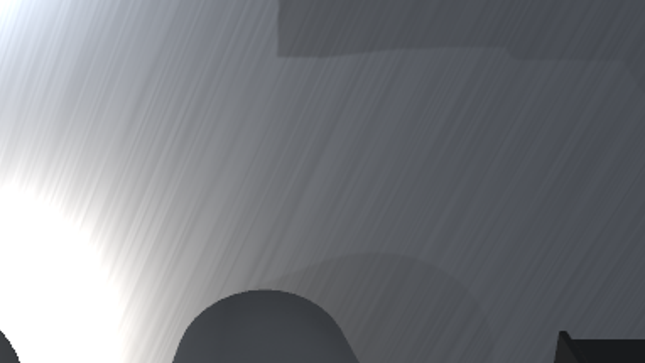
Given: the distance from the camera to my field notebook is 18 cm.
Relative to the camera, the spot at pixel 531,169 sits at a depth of 28.9 cm.
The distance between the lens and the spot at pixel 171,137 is 27.2 cm.
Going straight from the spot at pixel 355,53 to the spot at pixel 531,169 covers 7 cm.
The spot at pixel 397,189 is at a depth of 28.7 cm.
